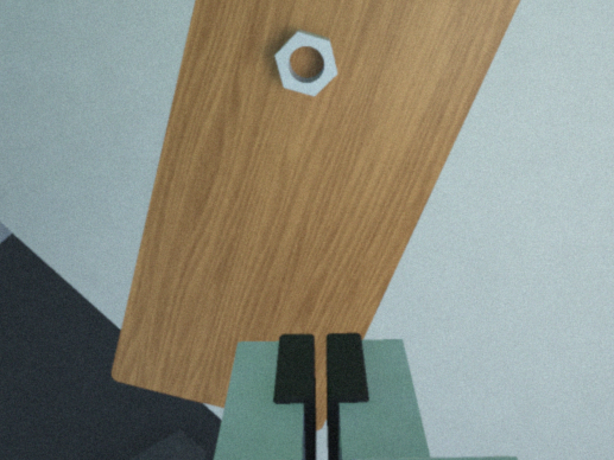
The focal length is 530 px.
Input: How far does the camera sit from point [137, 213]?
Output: Around 17.1 inches
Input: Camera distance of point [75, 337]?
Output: Around 59.2 inches
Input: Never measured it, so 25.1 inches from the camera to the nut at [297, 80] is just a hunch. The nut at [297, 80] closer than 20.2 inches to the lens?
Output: Yes
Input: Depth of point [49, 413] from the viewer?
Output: Around 64.3 inches
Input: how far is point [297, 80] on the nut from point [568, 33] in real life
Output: Around 7.6 inches
